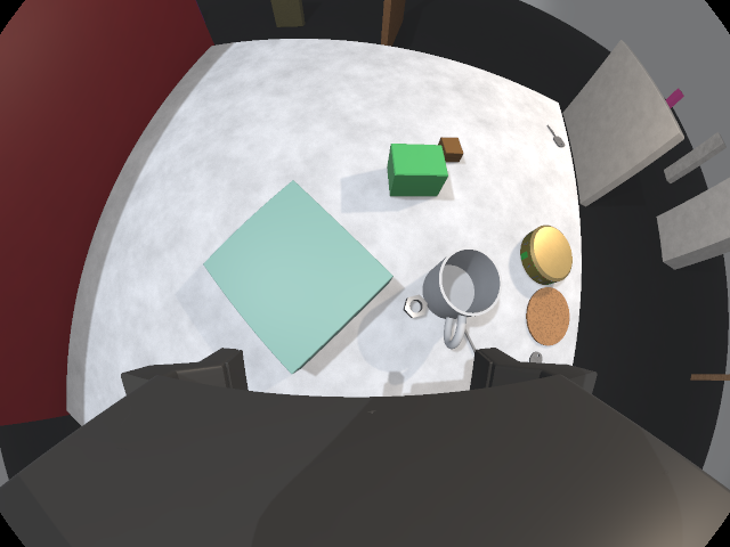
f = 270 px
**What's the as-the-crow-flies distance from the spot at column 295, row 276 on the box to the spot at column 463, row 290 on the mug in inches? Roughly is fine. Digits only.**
8

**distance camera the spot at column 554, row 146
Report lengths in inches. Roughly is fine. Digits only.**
16

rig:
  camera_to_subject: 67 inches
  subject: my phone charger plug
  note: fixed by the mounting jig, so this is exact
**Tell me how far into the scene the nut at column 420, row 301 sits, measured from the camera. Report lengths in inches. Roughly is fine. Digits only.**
13

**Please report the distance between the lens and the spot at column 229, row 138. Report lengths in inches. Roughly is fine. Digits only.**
15

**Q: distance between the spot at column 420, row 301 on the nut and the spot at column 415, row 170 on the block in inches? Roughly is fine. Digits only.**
6

